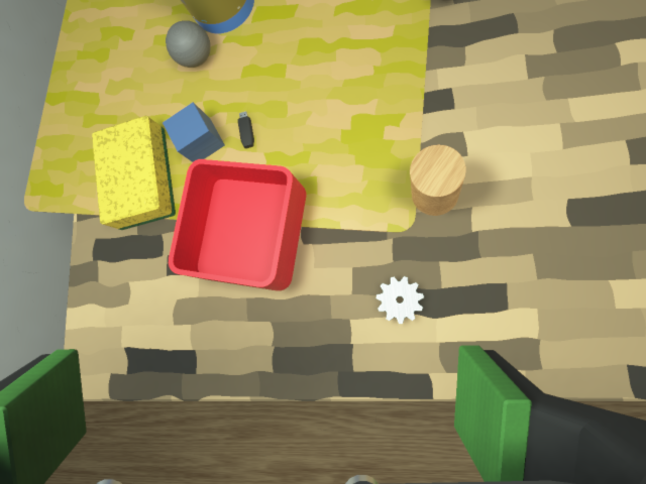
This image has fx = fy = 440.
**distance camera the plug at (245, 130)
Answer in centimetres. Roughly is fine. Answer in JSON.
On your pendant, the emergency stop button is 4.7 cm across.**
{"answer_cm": 42}

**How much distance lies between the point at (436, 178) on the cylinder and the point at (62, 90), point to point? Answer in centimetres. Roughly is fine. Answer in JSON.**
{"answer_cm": 43}

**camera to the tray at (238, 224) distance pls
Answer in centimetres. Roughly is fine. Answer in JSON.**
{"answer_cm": 41}

